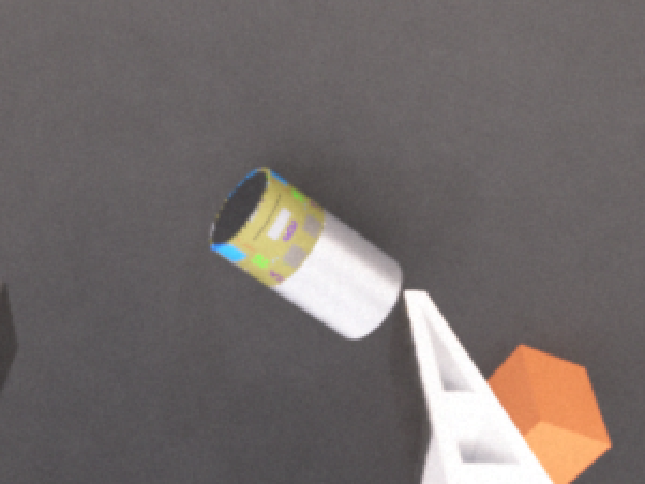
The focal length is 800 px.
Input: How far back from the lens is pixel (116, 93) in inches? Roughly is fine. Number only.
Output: 10
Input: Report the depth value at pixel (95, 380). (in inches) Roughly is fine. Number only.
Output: 14
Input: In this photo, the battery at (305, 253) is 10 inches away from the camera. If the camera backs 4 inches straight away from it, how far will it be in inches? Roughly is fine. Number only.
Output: 14
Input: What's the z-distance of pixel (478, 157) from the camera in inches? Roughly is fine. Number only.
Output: 10
